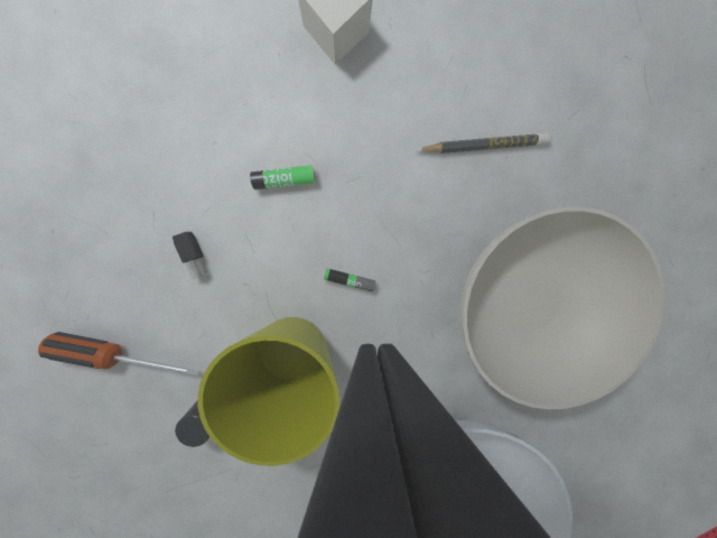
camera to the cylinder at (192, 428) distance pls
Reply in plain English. The depth at the cylinder at (192, 428) is 228mm.
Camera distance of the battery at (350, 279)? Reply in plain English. The range from the camera to the battery at (350, 279) is 243mm.
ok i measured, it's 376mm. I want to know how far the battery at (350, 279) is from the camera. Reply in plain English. The depth at the battery at (350, 279) is 376mm.
